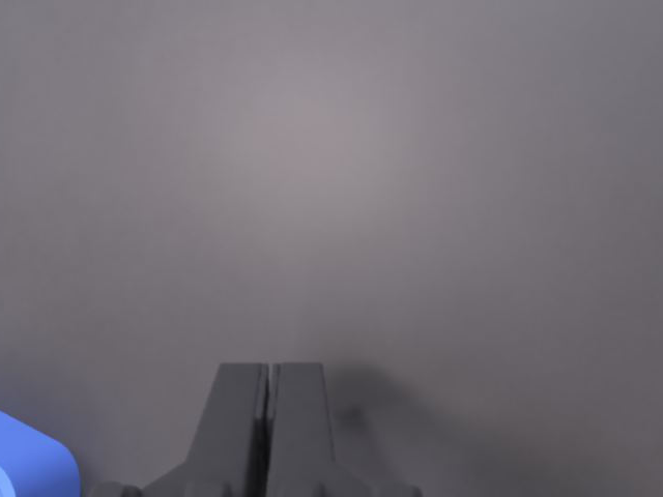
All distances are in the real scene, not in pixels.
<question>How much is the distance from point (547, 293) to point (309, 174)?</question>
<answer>2.2 inches</answer>
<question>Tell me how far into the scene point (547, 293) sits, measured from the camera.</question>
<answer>5 inches</answer>
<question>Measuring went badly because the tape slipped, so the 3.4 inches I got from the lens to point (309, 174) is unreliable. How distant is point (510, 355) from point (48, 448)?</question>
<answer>5.4 inches</answer>
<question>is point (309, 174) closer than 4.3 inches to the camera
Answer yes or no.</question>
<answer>No</answer>
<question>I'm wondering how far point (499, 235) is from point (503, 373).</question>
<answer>1 inch</answer>
